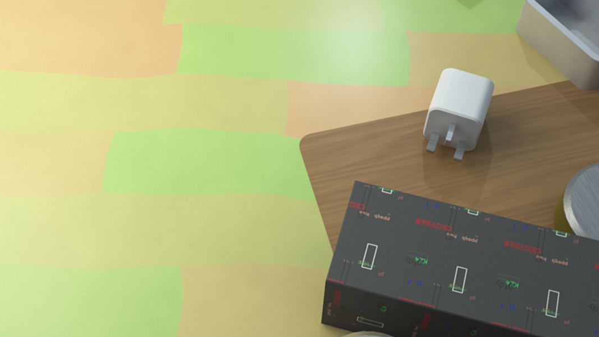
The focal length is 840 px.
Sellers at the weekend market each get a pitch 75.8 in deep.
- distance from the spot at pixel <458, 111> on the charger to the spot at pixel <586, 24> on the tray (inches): 7.5
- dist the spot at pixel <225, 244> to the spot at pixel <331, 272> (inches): 4.6
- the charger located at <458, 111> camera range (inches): 25.1
